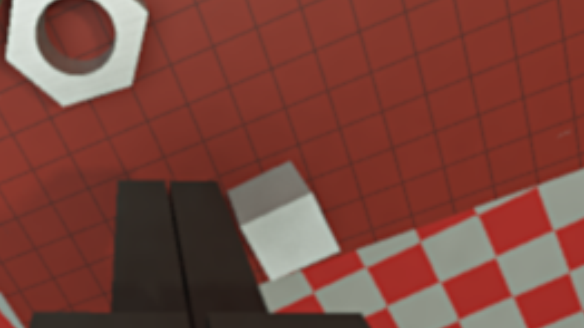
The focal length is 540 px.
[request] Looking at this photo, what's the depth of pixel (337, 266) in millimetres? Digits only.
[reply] 233
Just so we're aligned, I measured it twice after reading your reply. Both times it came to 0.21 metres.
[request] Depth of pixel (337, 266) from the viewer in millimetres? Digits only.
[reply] 210
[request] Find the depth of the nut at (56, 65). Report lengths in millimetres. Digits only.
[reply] 137
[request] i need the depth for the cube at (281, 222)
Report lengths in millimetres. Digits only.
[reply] 168
